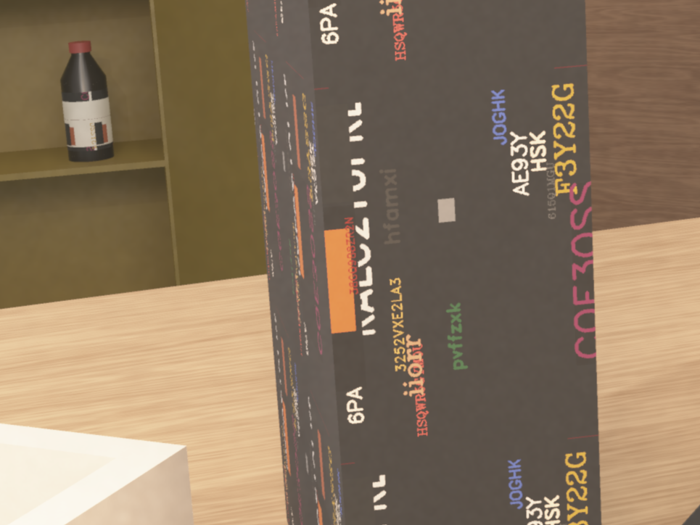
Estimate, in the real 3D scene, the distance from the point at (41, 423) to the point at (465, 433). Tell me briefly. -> About 31.6 centimetres.
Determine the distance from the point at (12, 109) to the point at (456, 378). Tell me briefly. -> Just about 200.5 centimetres.
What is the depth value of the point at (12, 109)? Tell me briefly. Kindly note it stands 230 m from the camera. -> About 227.9 centimetres, going by the photo. Is 230 m a typo?
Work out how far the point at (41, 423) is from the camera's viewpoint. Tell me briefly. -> 63.5 centimetres.
